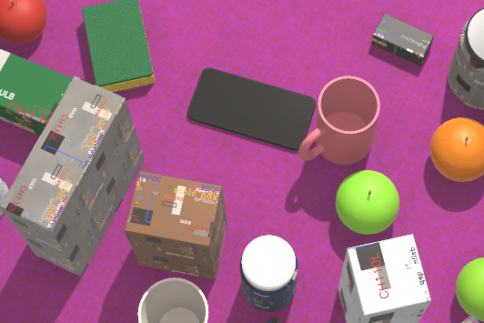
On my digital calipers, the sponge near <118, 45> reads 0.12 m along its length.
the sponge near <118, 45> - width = 0.07 m
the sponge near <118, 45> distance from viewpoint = 1.51 m
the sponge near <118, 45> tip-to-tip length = 0.12 m
